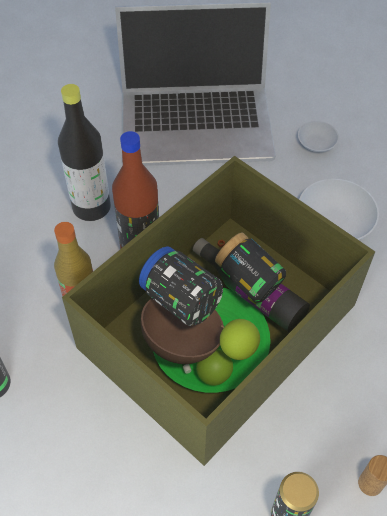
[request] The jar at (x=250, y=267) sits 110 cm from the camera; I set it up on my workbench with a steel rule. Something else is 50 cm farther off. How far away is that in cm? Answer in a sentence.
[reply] That would be 160 cm.
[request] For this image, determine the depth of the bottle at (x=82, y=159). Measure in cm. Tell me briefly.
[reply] 120.2 cm.
